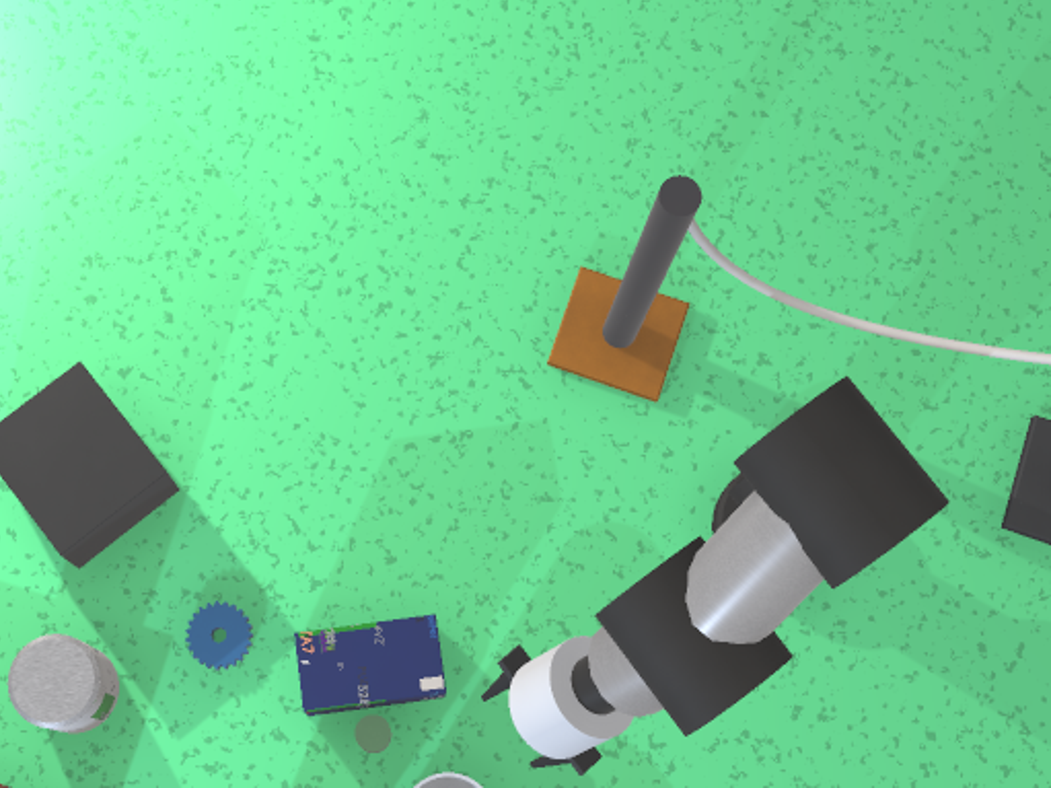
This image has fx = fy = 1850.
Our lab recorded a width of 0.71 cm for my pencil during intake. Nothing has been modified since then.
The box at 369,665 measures 7 cm across.
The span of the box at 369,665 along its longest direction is 12 cm.
